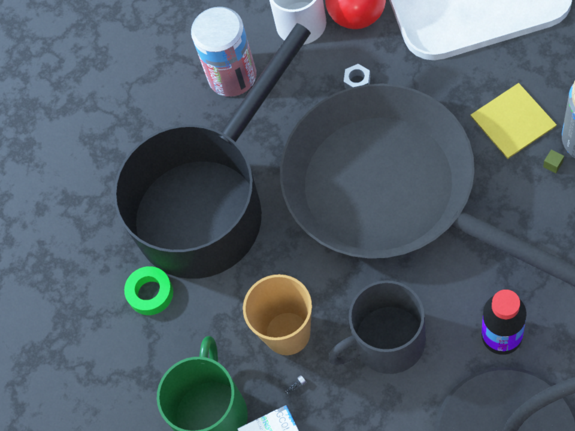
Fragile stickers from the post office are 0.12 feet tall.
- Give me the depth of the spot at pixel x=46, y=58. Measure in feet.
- 5.5 feet
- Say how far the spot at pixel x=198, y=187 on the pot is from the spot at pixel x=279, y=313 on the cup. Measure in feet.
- 0.7 feet
